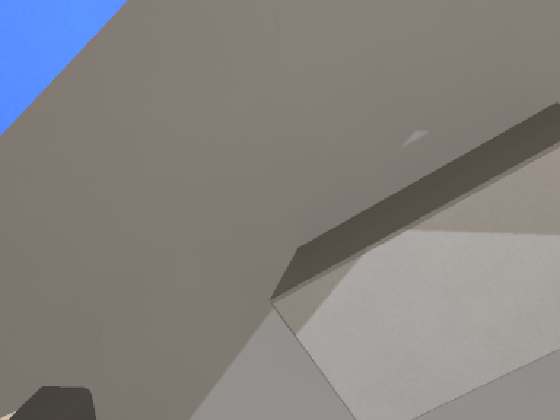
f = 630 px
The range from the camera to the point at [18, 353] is 20.1 cm.
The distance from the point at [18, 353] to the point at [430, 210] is 13.6 cm.
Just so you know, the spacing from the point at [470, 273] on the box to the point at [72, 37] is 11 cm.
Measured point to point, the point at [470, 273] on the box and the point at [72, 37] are 11 cm apart.
